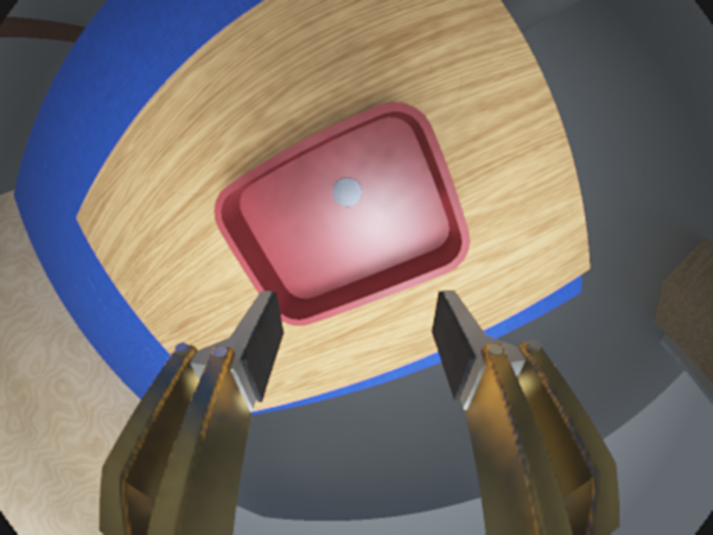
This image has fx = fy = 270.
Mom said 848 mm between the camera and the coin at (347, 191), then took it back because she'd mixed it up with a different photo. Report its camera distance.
About 209 mm
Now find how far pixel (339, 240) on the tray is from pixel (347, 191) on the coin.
About 43 mm
